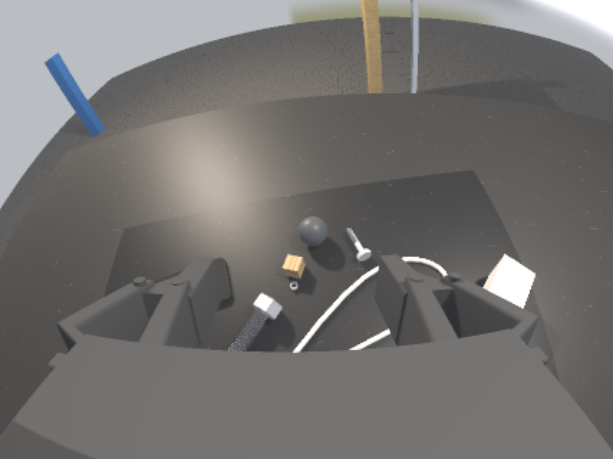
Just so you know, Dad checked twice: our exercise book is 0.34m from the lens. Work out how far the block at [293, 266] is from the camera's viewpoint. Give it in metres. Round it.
0.37m.
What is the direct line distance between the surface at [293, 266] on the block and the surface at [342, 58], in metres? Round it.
2.67m.
